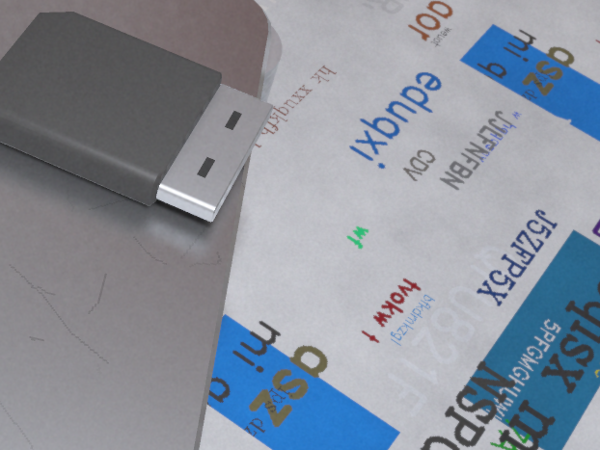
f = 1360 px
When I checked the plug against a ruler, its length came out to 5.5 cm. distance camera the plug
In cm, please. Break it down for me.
Physical size = 5.5 cm (given)
Edge pixels: (1, 60), (243, 165)
Apparent size = √((243 - 1)² + (165 - 60)²) = 264 px
Depth = focal length × physical size / apparent size = 1360 × 5.5 / 264 = 28.3 cm
